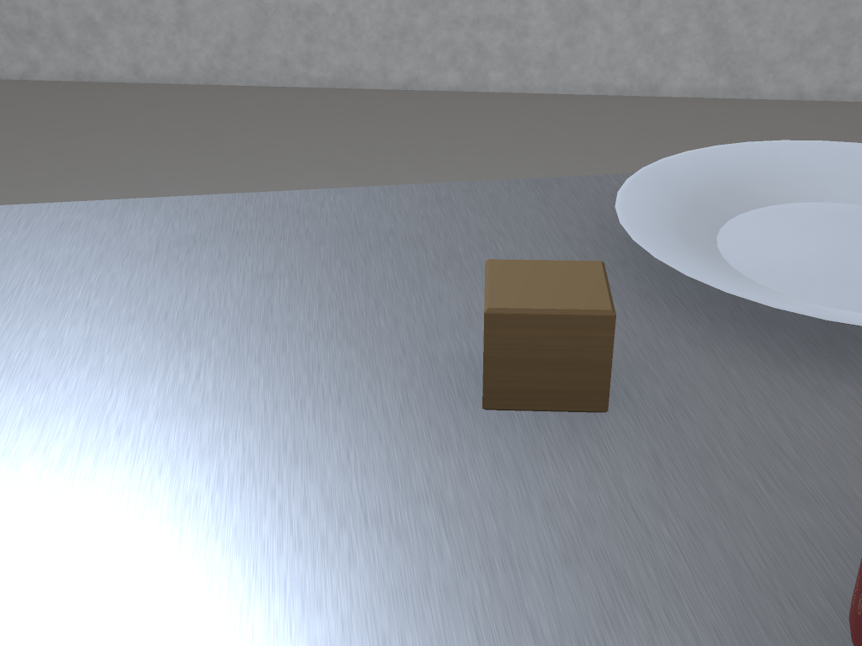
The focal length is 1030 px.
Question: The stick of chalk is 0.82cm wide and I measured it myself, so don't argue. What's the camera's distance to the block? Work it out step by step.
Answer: Actual size ≈ 3.8 cm
Edges: (484, 334), (614, 337)
Apparent size = √((614 - 484)² + (337 - 334)²) = 130 px
Distance = focal length × actual size / apparent size = 1030 × 3.8 / 130 = 30.1 cm
